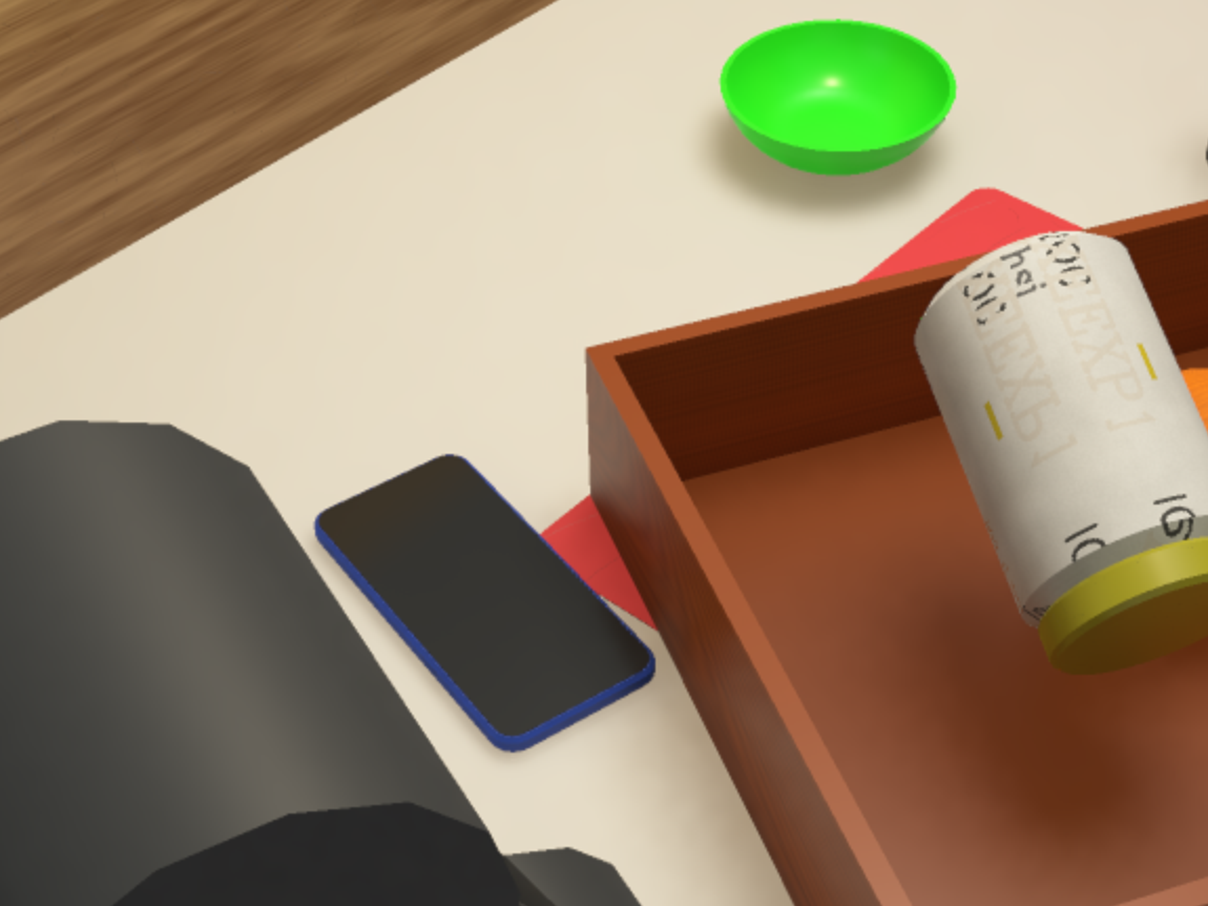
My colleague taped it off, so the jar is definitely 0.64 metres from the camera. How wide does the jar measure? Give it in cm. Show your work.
Depth = 64.0 cm (your figure)
Opposite edges: (973, 495), (1193, 407)
Size in the image = √((1193 − 973)² + (495 − 407)²) = 237 px
Focal length ≈ 1980 px
Physical size = depth × size in the image / focal length = 64.0 × 237 / 1980 = 7.7 cm
